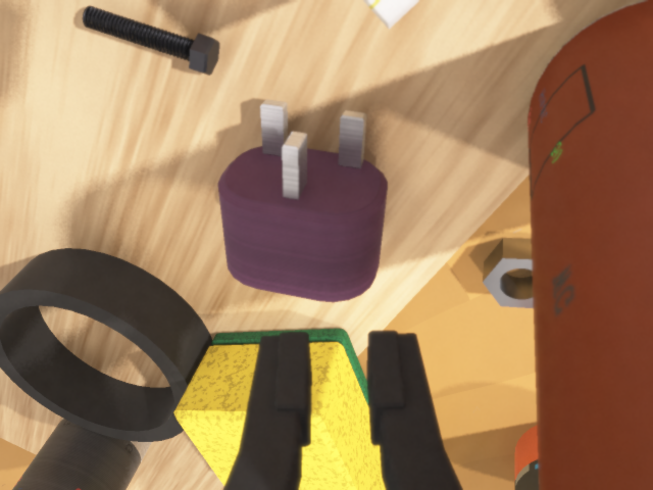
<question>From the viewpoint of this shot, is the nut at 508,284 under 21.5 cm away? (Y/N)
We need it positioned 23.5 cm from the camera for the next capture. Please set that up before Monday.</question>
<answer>Y</answer>
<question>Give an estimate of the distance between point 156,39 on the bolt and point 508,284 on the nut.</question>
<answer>roughly 12.4 cm</answer>
